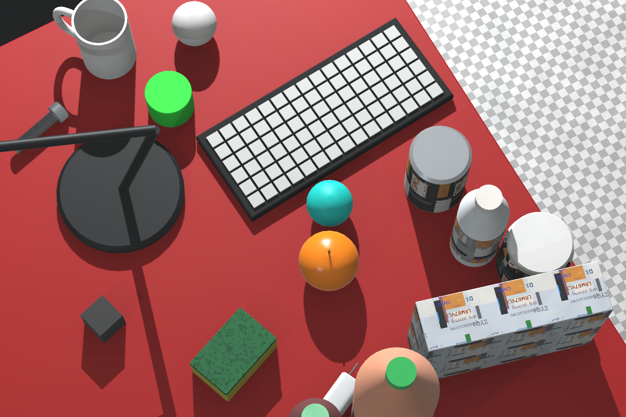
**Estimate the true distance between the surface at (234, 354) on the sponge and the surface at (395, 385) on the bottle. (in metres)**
Close to 0.34 meters.

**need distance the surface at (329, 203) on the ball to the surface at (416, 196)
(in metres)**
It comes to 0.11 meters.

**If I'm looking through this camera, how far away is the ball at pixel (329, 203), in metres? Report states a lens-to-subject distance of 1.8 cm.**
Roughly 1.82 meters. The 1.8 cm figure must have the wrong number or unit.

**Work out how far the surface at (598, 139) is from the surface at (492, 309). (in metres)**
They're about 1.14 meters apart.

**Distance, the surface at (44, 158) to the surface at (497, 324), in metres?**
Straight line: 0.62 meters.

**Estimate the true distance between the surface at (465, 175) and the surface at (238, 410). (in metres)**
Straight line: 0.39 meters.

